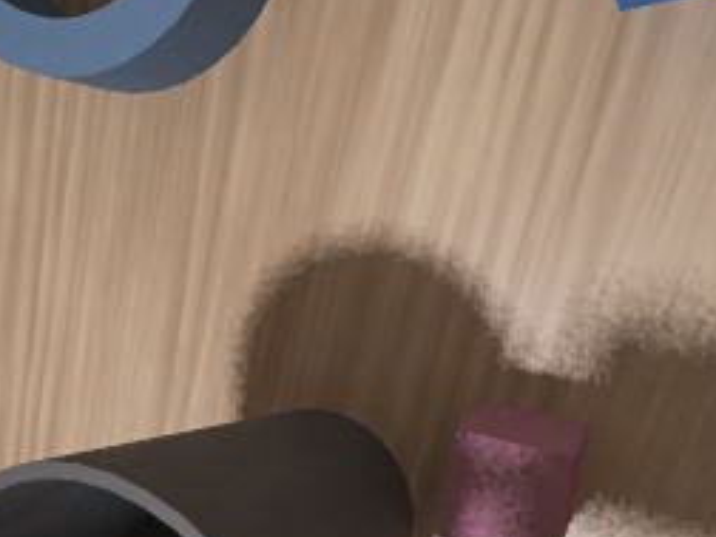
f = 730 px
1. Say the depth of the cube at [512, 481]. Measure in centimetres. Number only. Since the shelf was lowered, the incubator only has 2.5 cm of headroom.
14.9
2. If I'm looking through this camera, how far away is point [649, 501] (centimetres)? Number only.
16.2
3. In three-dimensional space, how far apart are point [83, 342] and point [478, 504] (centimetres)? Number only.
13.8
